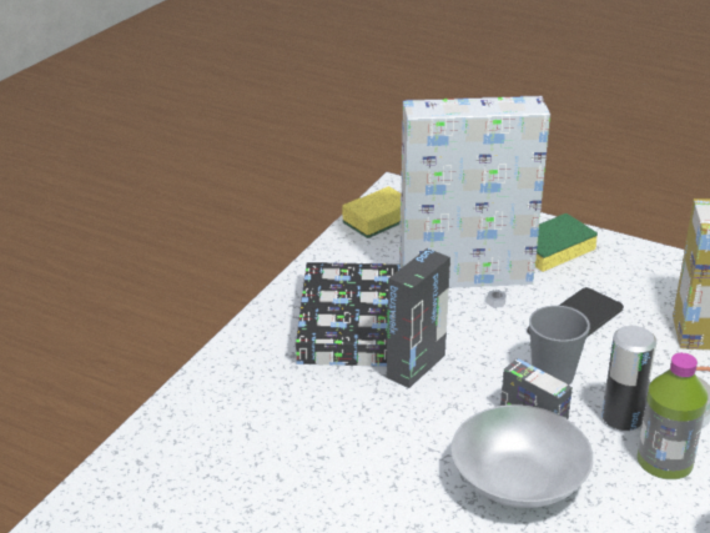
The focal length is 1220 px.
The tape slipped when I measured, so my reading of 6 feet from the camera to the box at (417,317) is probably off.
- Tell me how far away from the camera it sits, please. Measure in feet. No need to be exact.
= 5
